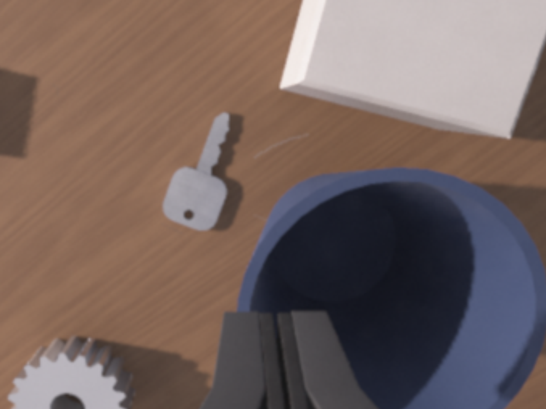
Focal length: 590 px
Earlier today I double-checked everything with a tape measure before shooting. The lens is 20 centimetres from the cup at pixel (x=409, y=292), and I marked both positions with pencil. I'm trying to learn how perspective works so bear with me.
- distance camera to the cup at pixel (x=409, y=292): 20 centimetres
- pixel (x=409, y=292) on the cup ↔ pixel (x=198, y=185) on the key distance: 8.1 centimetres
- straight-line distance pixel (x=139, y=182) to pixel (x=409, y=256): 9.9 centimetres
